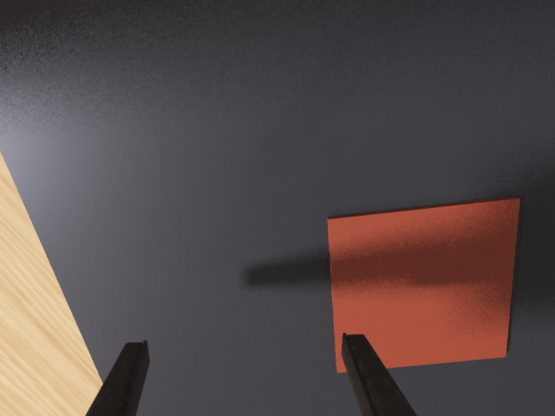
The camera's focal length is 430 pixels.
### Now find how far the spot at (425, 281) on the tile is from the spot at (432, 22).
9.3 cm.

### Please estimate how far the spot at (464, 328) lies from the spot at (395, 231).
5.2 cm.

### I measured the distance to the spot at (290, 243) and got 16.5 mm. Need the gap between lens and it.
I think there's been a mix-up: it looks like 16.5 cm, not 16.5 mm.

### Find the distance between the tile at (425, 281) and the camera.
17.1 cm.

